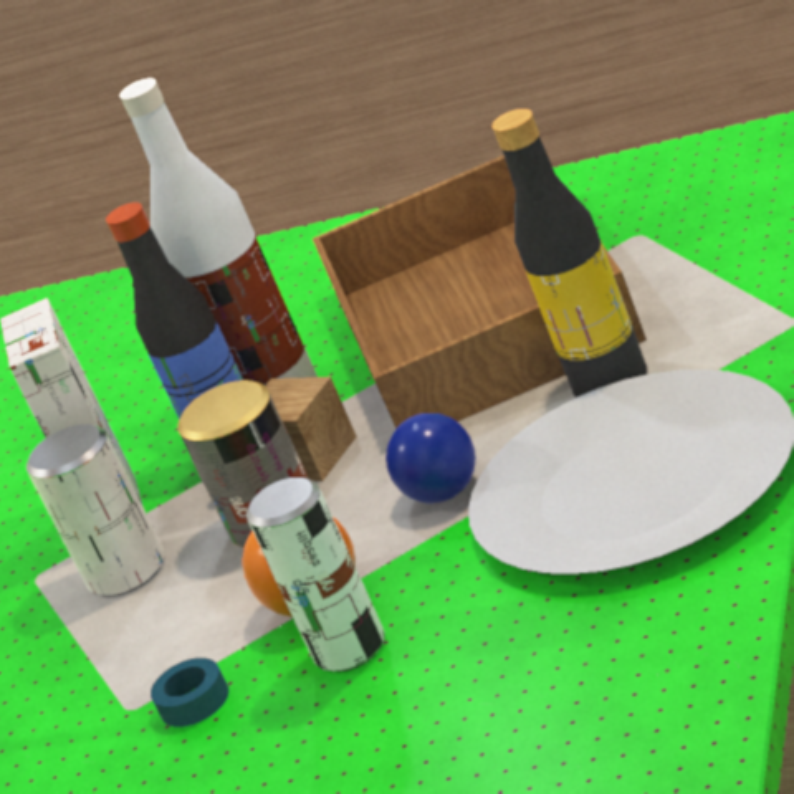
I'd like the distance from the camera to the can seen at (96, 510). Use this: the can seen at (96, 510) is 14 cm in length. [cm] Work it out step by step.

Real span ≈ 14.0 cm (as stated)
Edges: (57, 432), (135, 589)
Span in pixels = √((135 − 57)² + (589 − 432)²) = 175 px
Focal length ≈ 2520 px
Distance = focal length × real span / span in pixels = 2520 × 14.0 / 175 = 201.6 cm
